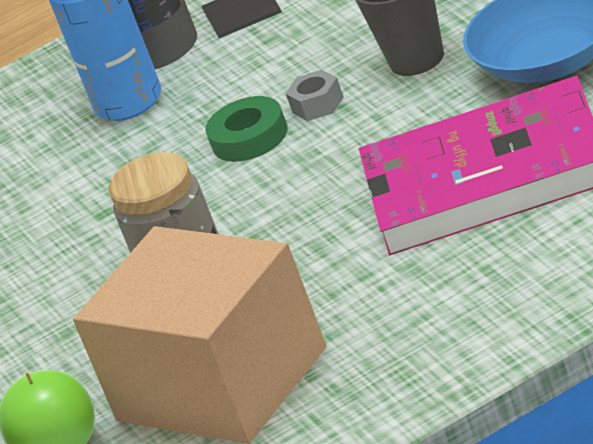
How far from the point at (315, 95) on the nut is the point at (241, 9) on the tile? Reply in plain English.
My estimate is 0.21 metres.
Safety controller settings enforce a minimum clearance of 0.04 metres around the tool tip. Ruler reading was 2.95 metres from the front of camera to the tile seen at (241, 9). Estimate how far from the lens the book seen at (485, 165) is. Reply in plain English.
That's 2.6 metres.
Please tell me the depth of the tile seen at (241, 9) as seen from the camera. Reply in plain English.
That's given as 2.95 metres.
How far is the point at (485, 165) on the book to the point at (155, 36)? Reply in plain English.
It comes to 0.42 metres.
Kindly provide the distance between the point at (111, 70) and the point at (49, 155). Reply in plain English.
0.09 metres
